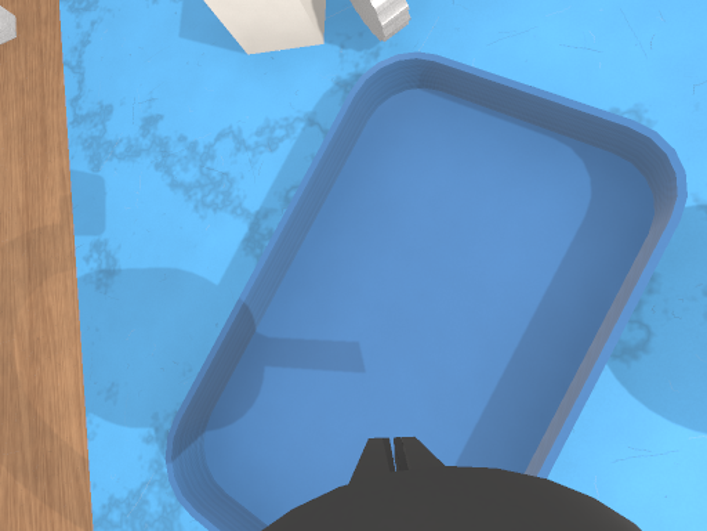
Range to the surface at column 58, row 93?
138.2 cm from the camera.
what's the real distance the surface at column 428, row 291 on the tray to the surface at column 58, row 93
approx 157.1 cm
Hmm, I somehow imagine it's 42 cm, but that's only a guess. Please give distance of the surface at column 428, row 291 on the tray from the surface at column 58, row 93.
Somewhere around 157.1 cm.
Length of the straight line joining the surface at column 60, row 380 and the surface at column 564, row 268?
It's about 135.3 cm.
